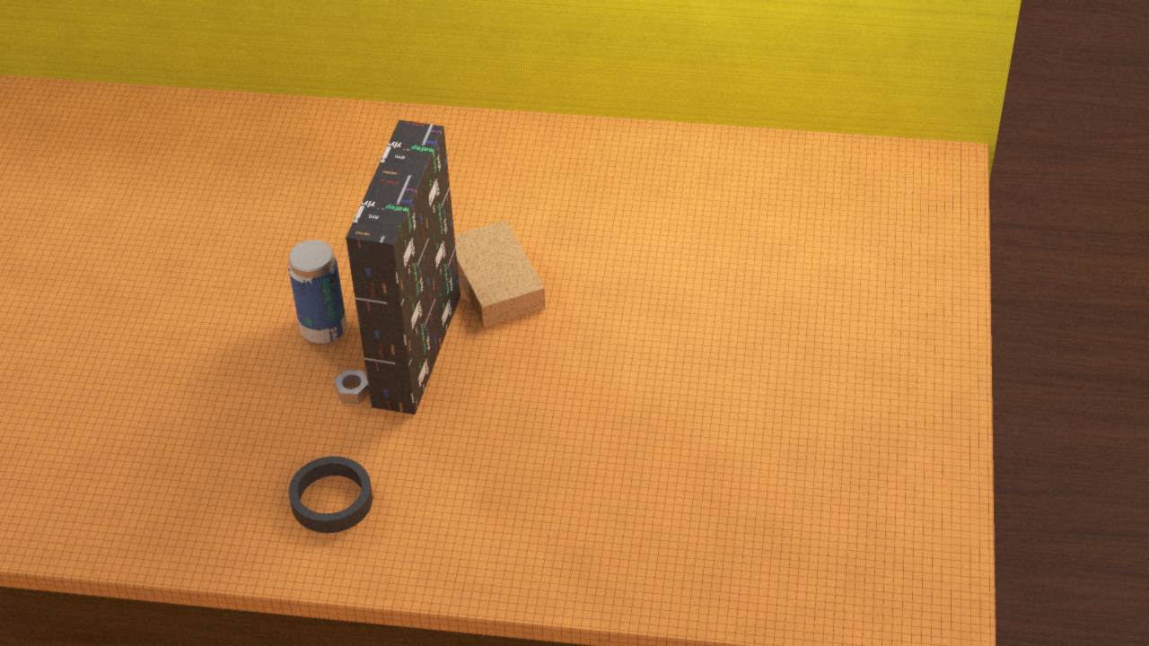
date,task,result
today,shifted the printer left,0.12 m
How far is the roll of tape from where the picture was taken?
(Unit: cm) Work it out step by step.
True size: about 9.6 cm
Edge pixels: (290, 501), (371, 488)
Size in the image = sqrt((371 - 290)^2 + (501 - 488)^2) = 82 px
Focal length: about 1950 px
Depth = focal length * true size / size in the image = 1950 * 9.6 / 82 = 228.3 cm
